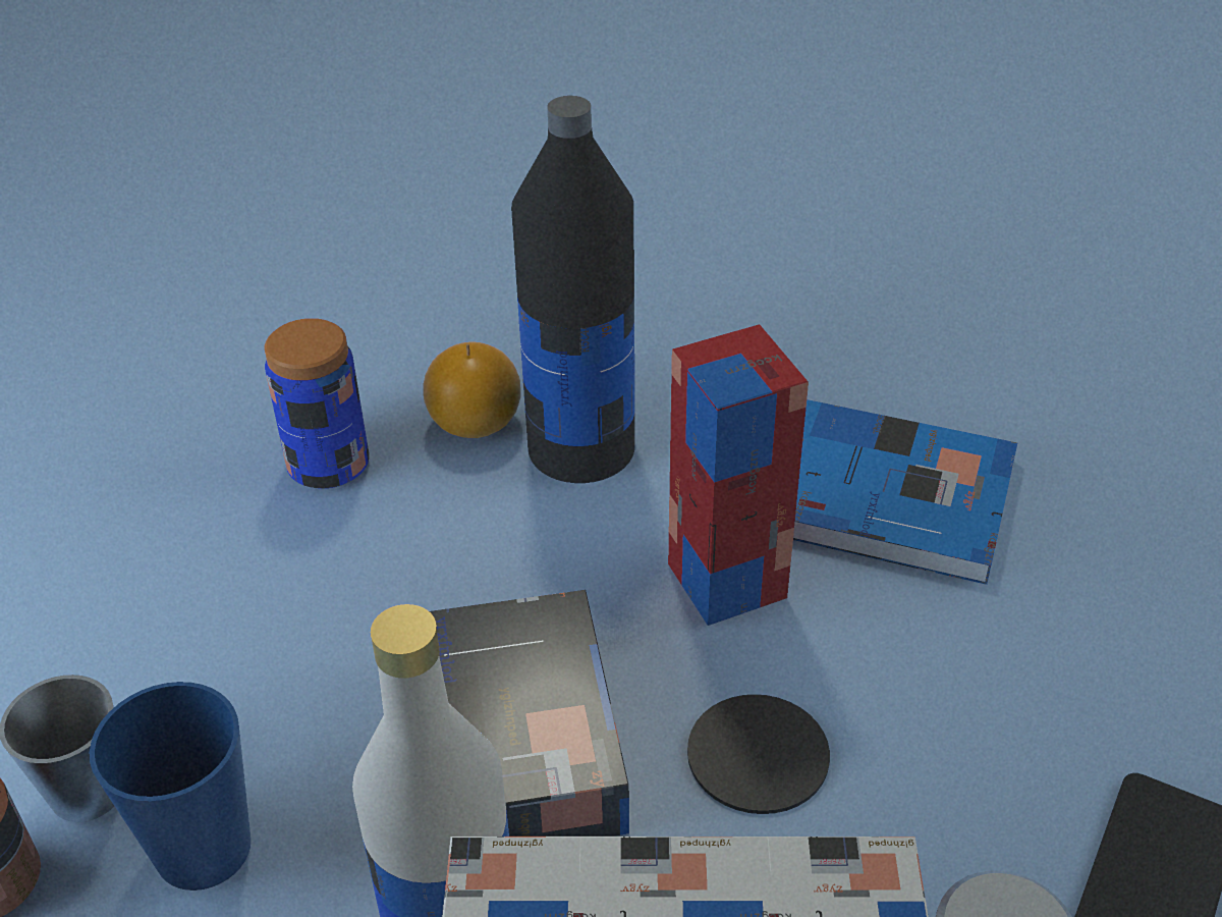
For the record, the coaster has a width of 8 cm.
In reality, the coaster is 8 cm wide.
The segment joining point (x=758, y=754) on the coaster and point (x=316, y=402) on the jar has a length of 36 cm.
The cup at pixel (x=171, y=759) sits 79 cm from the camera.
